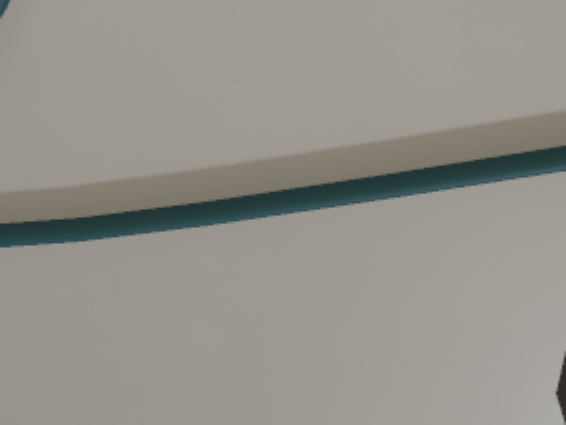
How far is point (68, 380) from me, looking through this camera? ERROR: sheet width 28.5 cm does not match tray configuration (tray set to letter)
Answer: about 23.8 cm
